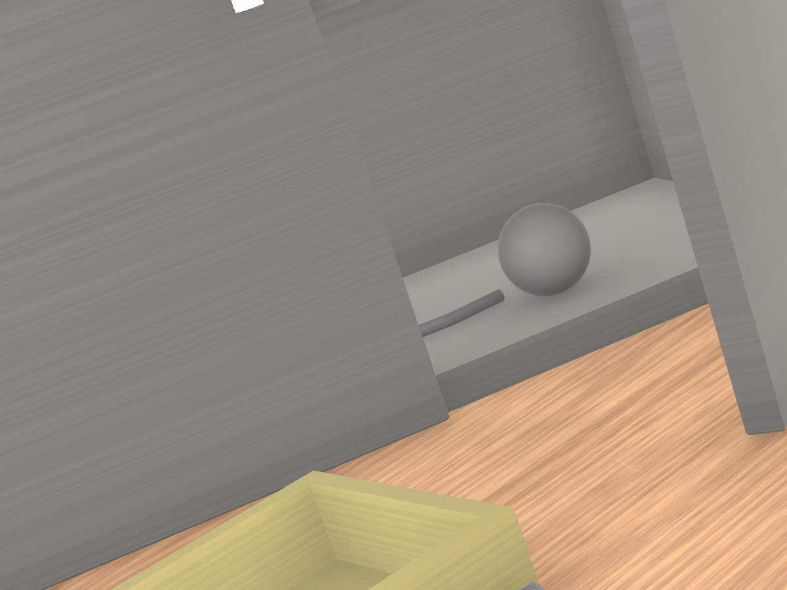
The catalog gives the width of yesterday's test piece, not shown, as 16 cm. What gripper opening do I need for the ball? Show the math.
Depth ~ 73.6 cm
Edge pixels: (498, 249), (590, 249)
Apparent span = 590 - 498 = 92 px
Focal length ~ 1620 px
True span = depth * apparent span / focal length = 73.6 * 92 / 1620 = 4.2 cm
